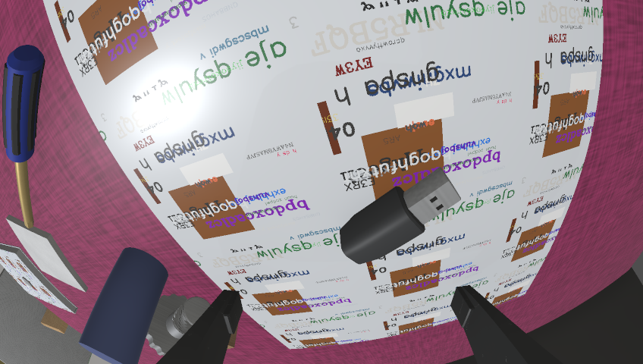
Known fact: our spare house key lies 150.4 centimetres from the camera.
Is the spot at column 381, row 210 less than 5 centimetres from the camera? no
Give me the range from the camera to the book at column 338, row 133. 6 centimetres
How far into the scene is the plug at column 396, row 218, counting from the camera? 6 centimetres
